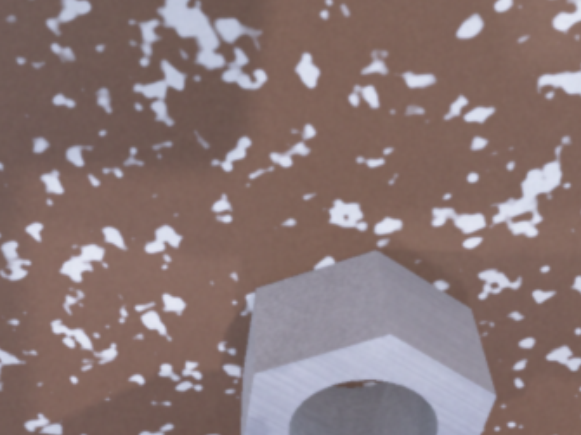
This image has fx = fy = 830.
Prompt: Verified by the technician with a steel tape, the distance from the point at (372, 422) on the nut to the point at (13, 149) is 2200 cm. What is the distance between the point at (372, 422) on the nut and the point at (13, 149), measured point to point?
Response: 2200 cm can't be right. It looks like about 8 cm.

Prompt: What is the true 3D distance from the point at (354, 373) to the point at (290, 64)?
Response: Approximately 4.8 cm

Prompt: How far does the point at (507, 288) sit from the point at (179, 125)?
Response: Approximately 6.4 cm

